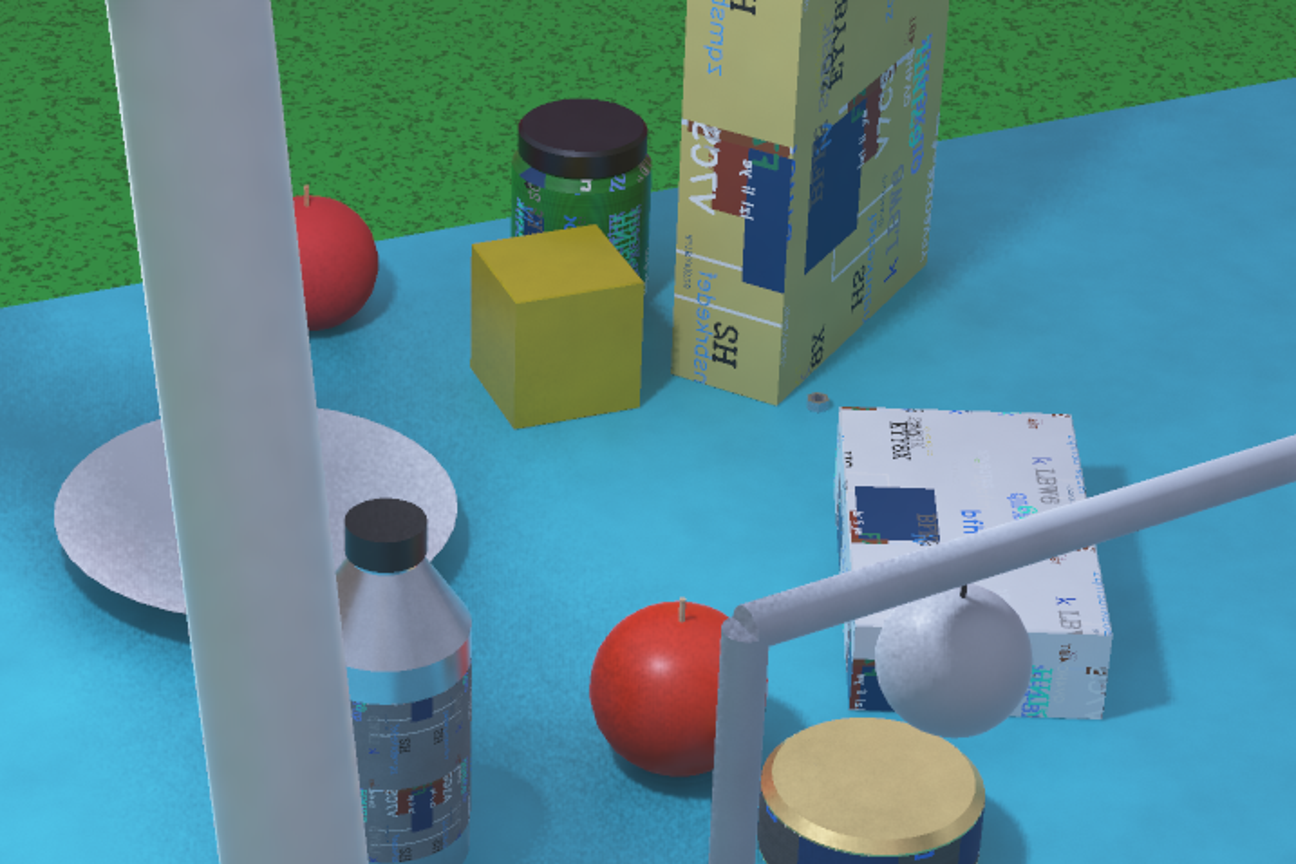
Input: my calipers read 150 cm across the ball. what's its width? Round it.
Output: Roughly 4 cm. The 150 cm figure must have the wrong number or unit.
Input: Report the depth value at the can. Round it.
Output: 129 cm
